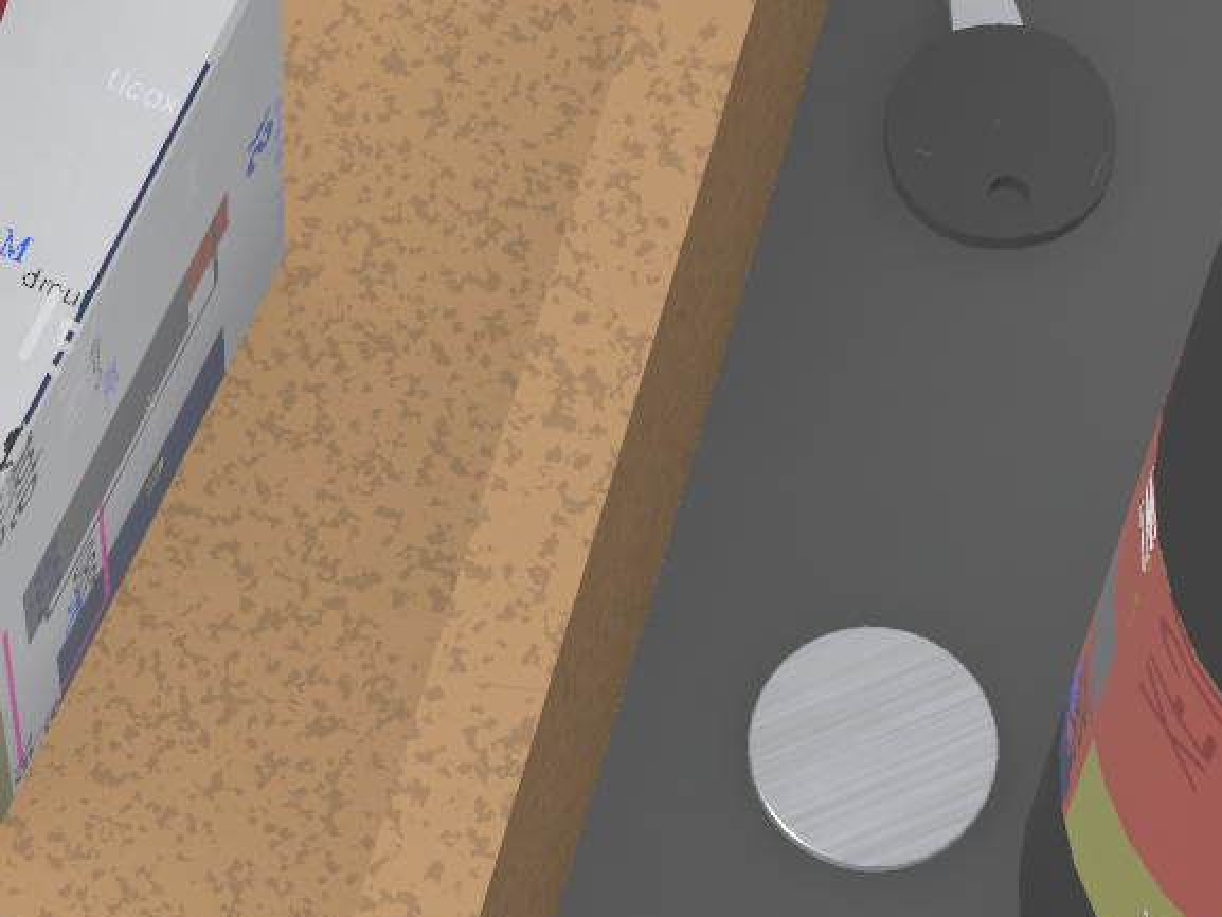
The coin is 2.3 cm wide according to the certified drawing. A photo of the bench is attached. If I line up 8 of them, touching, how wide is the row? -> 18.4 cm
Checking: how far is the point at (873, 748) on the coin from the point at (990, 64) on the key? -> 6.9 cm
